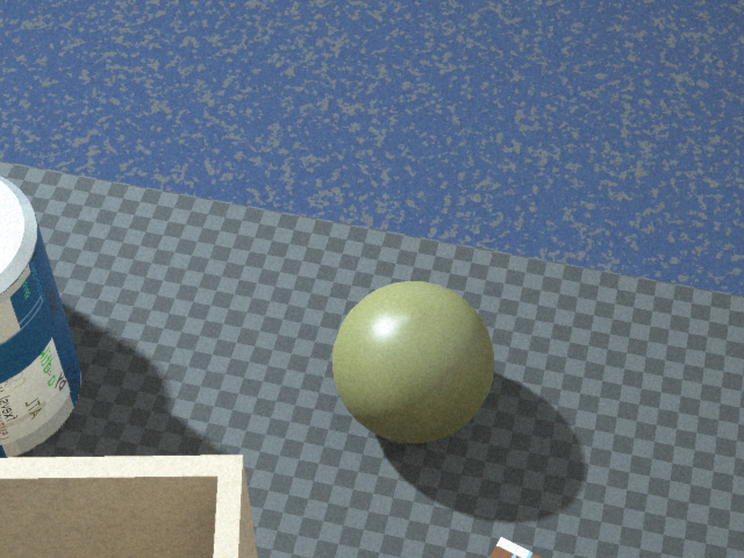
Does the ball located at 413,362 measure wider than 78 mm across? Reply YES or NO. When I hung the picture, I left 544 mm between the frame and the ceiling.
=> NO
